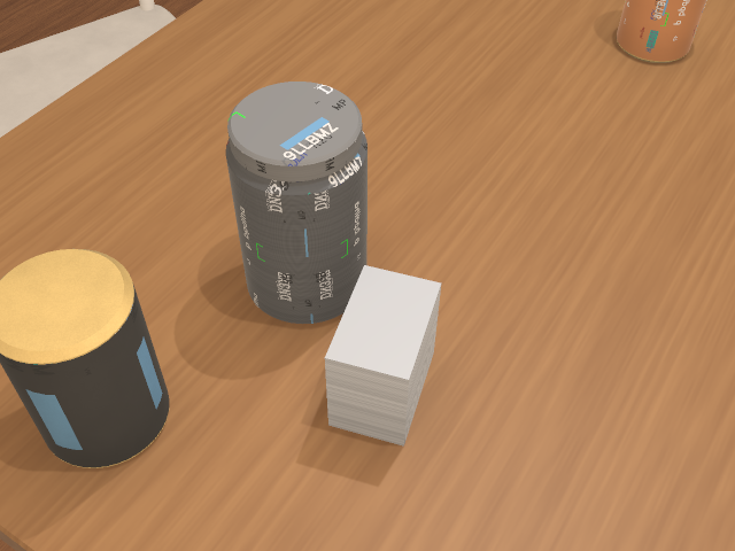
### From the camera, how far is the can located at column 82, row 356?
About 39 centimetres.

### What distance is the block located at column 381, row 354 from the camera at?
About 43.6 centimetres.

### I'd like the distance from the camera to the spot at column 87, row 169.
About 63.6 centimetres.

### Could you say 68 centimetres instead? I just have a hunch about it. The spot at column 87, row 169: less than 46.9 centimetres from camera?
Nope.

